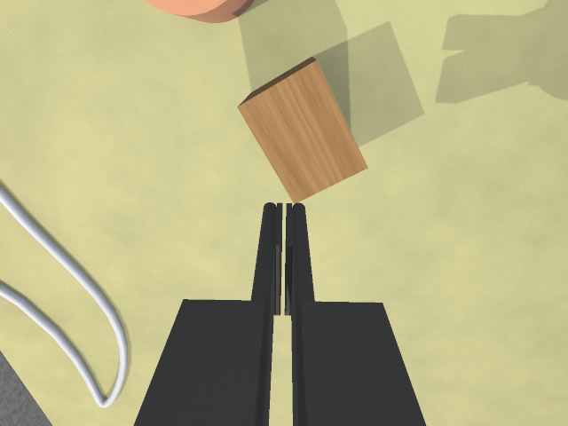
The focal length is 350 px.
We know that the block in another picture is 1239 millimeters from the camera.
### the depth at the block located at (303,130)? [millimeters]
roughly 155 millimeters

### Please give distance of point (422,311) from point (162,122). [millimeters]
roughly 225 millimeters

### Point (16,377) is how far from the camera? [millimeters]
roughly 594 millimeters

